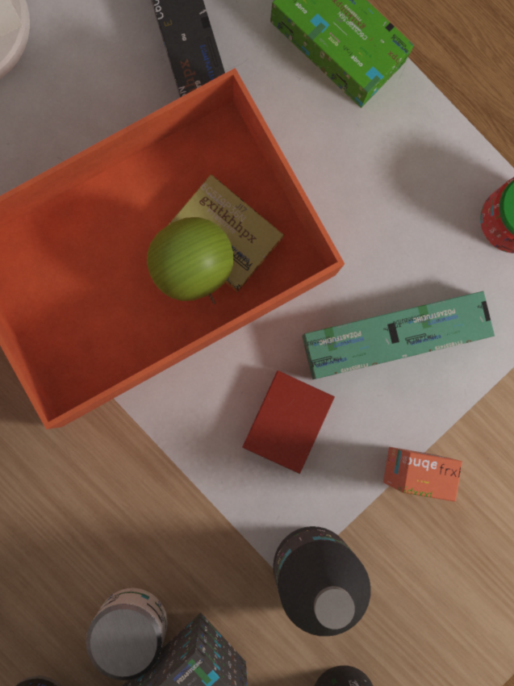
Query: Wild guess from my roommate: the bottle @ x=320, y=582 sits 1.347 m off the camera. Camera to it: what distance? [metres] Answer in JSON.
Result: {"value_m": 1.19}
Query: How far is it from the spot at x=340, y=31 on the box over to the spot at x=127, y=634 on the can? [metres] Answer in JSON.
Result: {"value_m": 0.578}
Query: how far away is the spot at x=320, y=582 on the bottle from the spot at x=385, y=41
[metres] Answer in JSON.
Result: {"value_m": 0.511}
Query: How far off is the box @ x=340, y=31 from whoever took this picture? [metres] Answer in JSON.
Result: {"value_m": 1.385}
